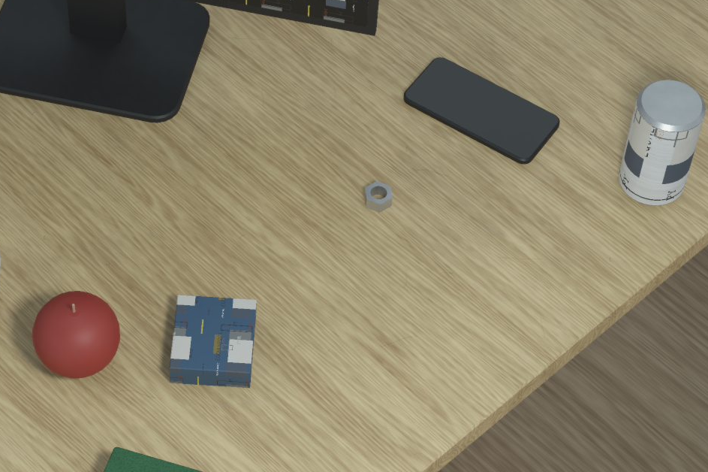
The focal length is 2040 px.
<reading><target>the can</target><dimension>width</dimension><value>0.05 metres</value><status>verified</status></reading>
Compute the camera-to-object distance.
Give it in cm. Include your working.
True size = 5.0 cm (from the question)
Edges: (628, 134), (693, 150)
Size in the image = sqrt((693 - 628)^2 + (150 - 134)^2) = 67 px
Distance = focal length * true size / size in the image = 2040 * 5.0 / 67 = 152.2 cm
